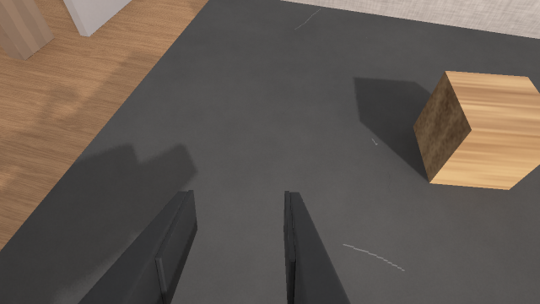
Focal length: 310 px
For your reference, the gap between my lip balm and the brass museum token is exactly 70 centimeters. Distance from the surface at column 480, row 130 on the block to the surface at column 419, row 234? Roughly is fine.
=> 6 centimeters.
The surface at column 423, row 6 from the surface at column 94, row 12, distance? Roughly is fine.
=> 138 centimeters.
